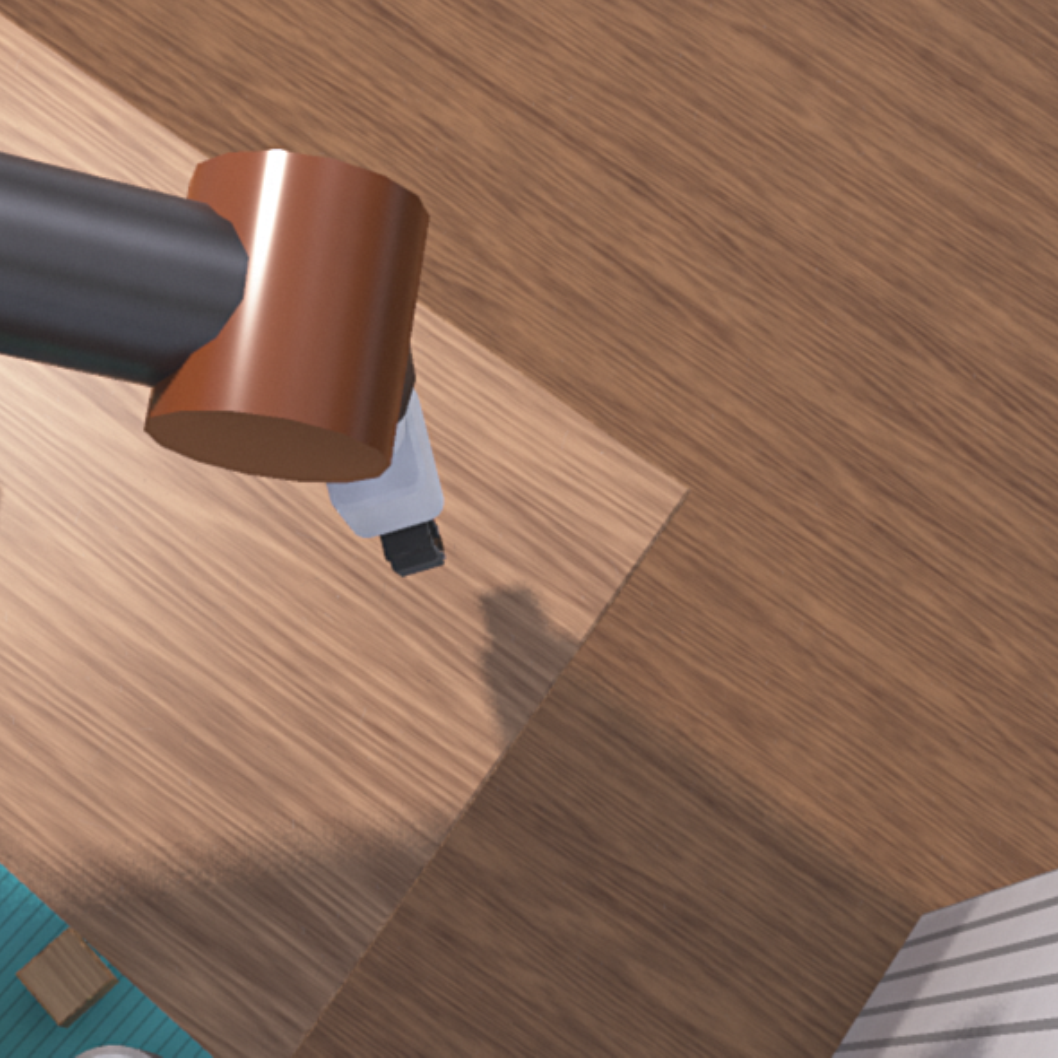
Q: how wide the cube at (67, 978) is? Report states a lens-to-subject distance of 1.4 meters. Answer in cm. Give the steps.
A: Depth = 140.0 cm (from the question)
Edge pixels: (40, 1001), (94, 954)
Size in pixels = √((94 − 40)² + (1001 − 954)²) = 72 px
Focal length ≈ 2430 px
Physical size = depth × size in pixels ÷ focal length = 140.0 × 72 ÷ 2430 = 4.1 cm
